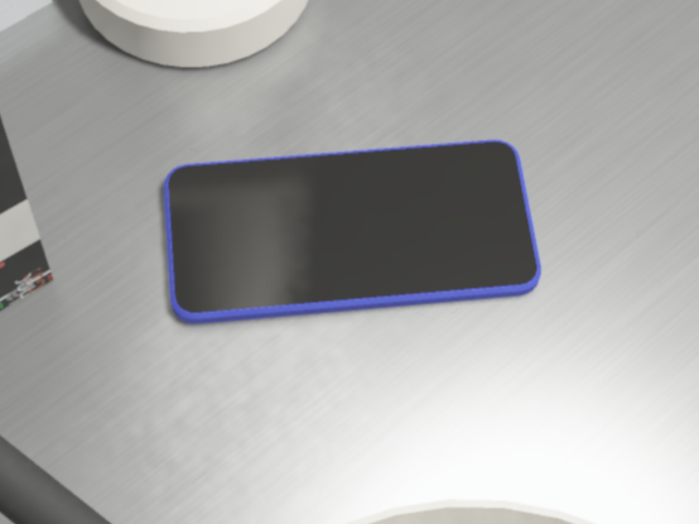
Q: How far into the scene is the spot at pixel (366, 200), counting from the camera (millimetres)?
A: 654
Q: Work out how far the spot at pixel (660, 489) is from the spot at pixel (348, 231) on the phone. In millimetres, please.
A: 171
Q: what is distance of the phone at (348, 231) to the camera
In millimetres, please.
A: 647
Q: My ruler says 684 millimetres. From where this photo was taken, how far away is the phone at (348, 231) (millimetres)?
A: 684
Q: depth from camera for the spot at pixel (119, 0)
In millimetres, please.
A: 708
